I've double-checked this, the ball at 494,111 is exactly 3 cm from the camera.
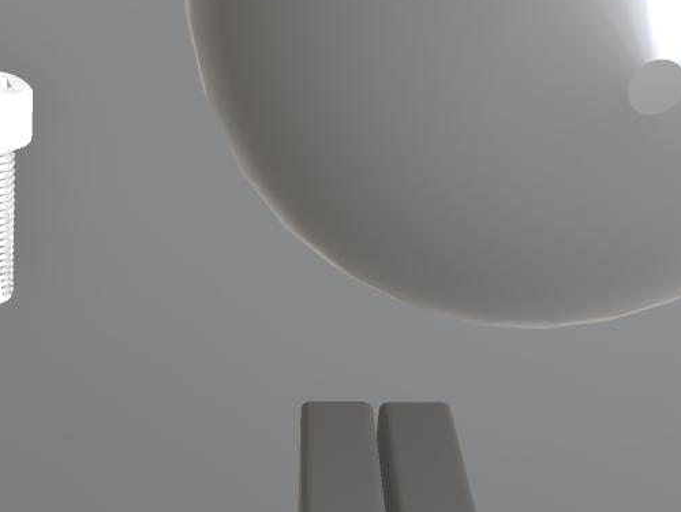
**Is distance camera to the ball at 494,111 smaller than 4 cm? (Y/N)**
Y

